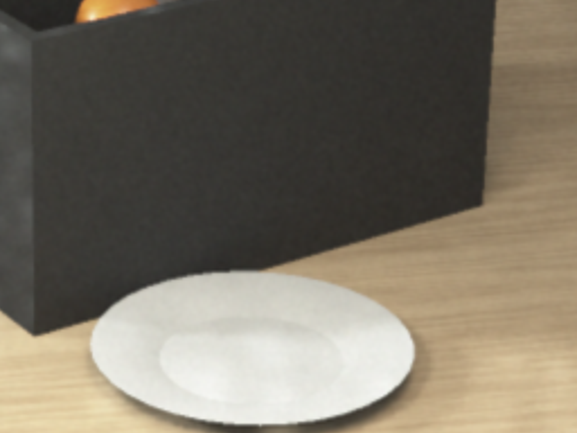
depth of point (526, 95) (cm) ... 228
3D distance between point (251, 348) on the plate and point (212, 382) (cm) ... 6
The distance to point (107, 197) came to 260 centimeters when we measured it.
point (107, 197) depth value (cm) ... 260
